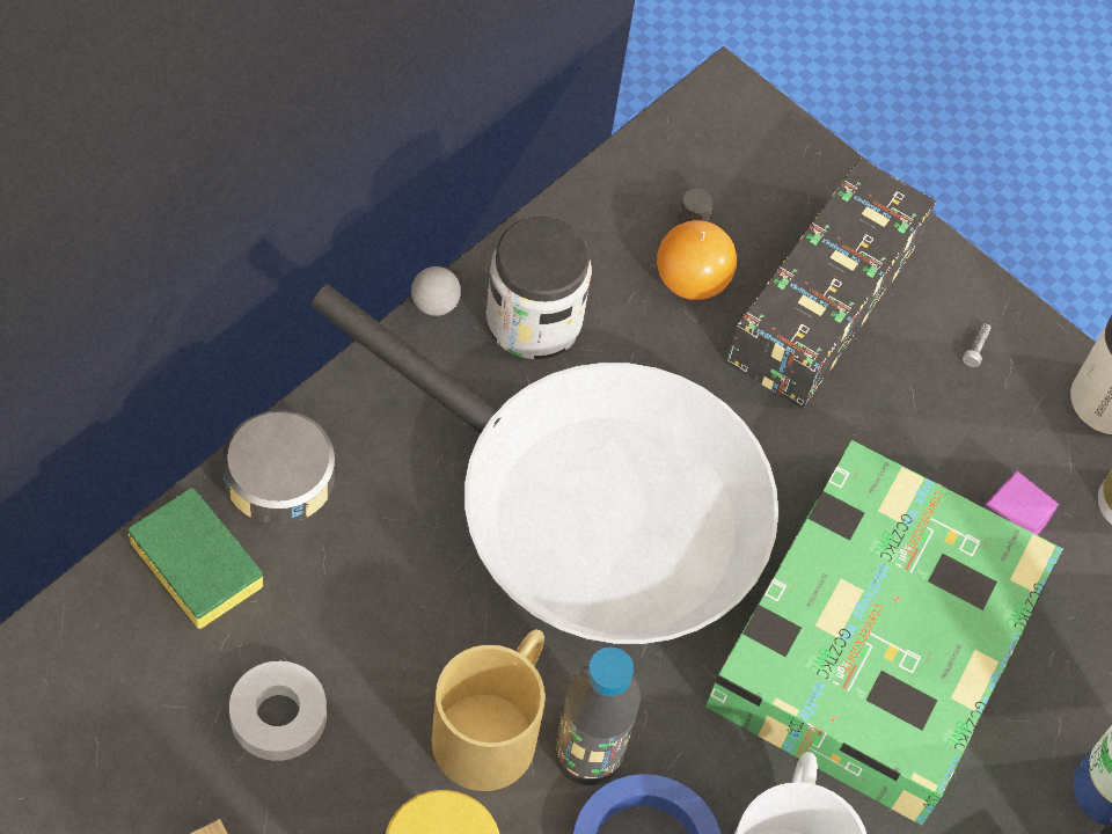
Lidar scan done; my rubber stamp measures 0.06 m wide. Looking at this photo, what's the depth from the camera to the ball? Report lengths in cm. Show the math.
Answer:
Actual size ≈ 3.8 cm
Edge pixels: (414, 301), (456, 280)
Size in the image = √((456 - 414)² + (301 - 280)²) = 47 px
Focal length ≈ 2180 px
Depth = focal length · actual size / size in the image = 2180 · 3.8 / 47 = 176.3 cm
